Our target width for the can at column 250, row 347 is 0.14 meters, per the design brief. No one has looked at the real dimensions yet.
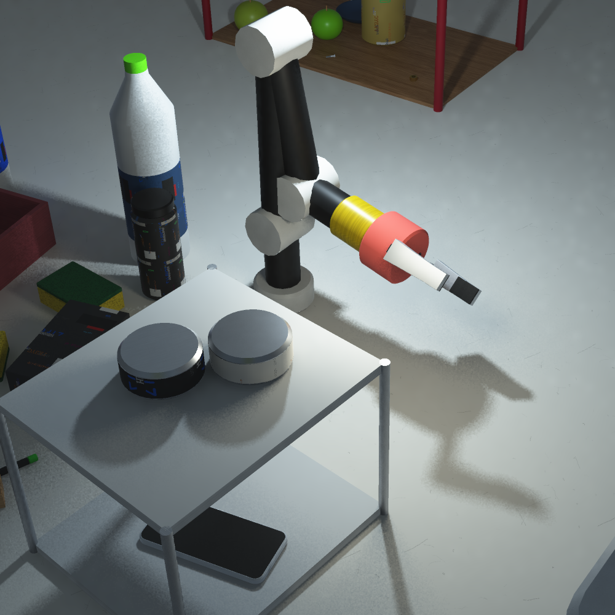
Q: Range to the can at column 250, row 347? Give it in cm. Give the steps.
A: Actual span ≈ 8.3 cm
Endpoints: (208, 347), (293, 347)
Span in pixels = 293 - 208 = 85 px
Focal length ≈ 1170 px
Depth = focal length · actual span / span in pixels = 1170 · 8.3 / 85 = 114.2 cm
